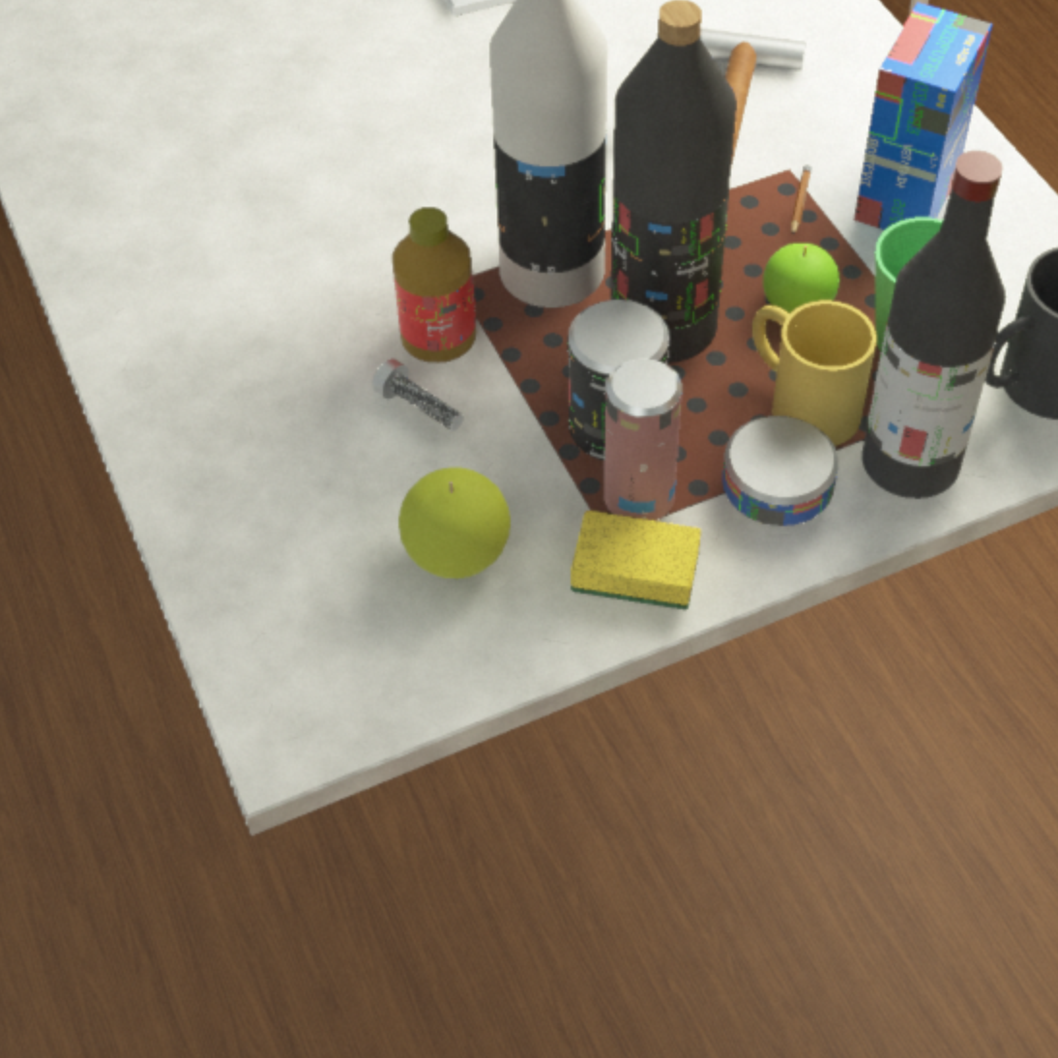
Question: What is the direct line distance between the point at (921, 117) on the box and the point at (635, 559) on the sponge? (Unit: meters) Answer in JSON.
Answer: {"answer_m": 0.44}

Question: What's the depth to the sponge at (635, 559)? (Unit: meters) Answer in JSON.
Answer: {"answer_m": 1.3}

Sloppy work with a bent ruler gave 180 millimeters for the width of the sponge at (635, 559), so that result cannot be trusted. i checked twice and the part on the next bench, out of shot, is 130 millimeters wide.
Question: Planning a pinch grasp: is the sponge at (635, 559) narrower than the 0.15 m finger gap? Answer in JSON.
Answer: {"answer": true}

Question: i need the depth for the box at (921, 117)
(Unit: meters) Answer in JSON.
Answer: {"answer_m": 1.44}

